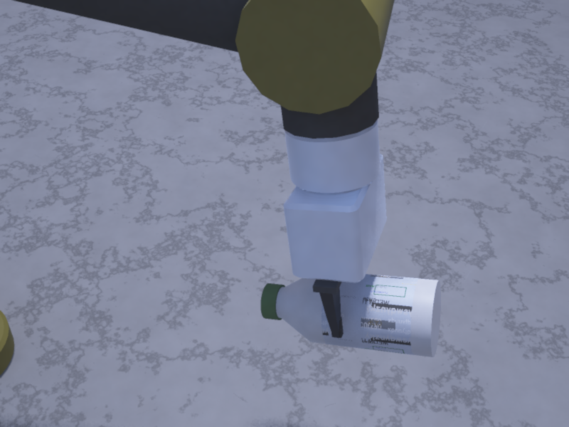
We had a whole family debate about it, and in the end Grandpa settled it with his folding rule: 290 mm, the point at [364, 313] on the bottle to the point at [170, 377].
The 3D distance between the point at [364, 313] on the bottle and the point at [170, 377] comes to 290 mm.
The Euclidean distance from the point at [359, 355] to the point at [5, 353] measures 380 mm.
